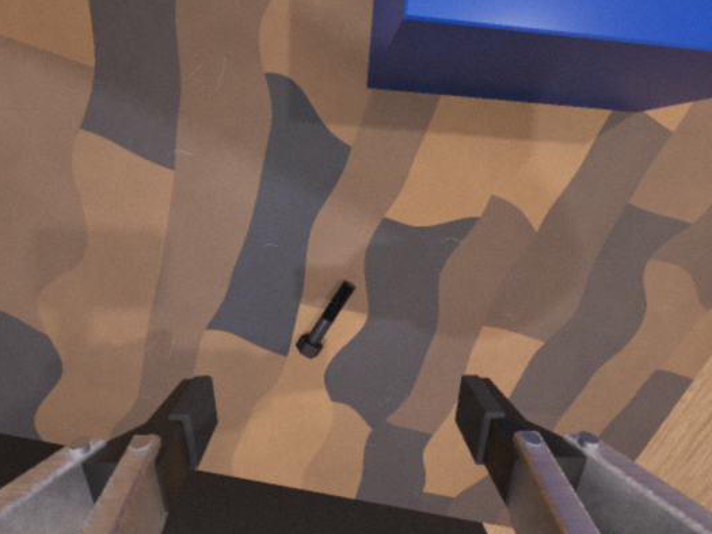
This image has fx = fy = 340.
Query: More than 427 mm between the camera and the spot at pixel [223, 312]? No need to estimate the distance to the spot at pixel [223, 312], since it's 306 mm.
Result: Nope.
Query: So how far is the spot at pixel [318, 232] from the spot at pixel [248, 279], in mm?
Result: I get 75 mm.
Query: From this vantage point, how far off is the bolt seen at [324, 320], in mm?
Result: 300 mm from the camera.
